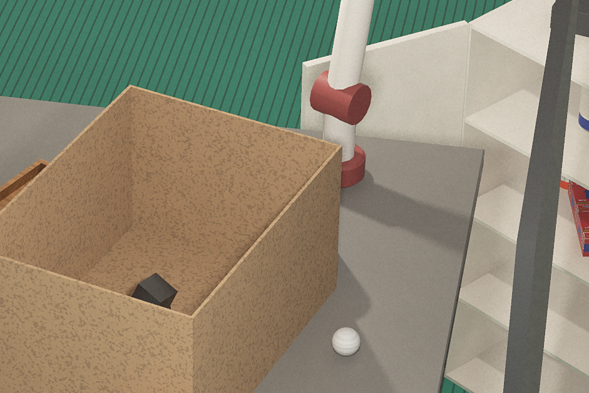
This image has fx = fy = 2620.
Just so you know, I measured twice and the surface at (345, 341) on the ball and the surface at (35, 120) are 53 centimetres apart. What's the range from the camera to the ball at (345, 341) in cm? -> 253 centimetres
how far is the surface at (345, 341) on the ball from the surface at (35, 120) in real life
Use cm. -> 53 centimetres
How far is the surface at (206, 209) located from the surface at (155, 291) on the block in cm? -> 15 centimetres
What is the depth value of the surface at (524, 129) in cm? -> 327 centimetres
